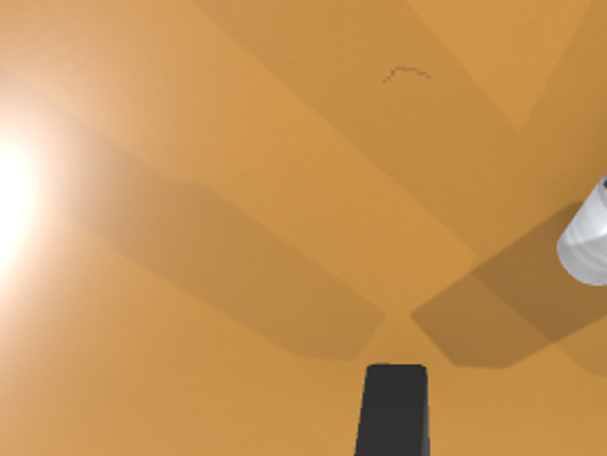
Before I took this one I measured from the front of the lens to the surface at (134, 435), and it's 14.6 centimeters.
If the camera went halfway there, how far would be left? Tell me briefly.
Going by the figure you gave, it's 7.3 centimeters.
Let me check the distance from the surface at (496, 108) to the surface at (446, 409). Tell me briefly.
Straight line: 6.3 centimeters.
